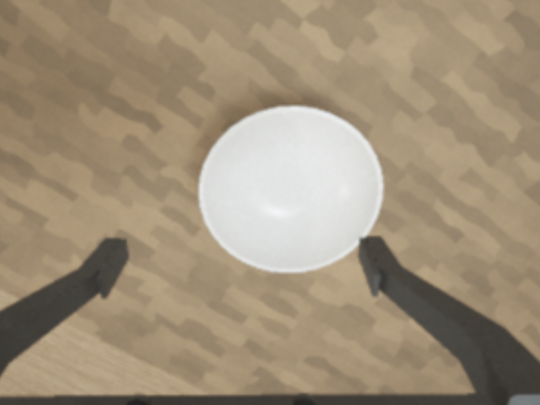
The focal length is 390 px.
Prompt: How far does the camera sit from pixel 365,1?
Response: 0.298 metres

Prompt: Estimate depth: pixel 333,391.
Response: 0.502 metres

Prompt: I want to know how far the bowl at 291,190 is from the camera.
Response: 0.372 metres

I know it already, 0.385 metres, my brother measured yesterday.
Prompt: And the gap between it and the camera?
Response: 0.385 metres

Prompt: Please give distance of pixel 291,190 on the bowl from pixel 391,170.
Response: 0.1 metres

